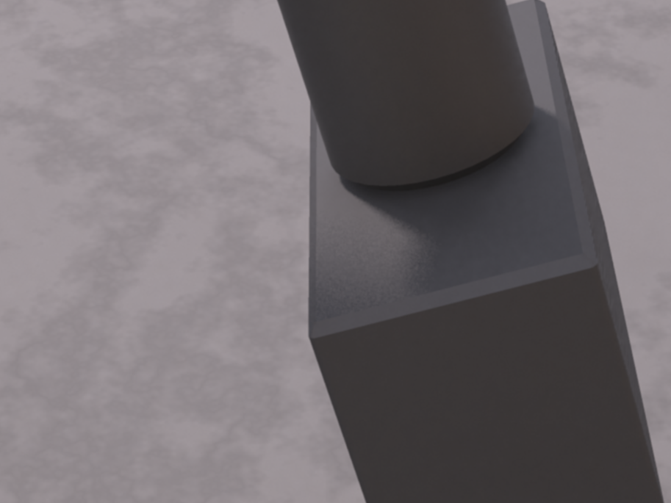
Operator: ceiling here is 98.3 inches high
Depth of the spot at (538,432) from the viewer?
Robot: 17.5 inches
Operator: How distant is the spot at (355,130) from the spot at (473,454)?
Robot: 2.5 inches
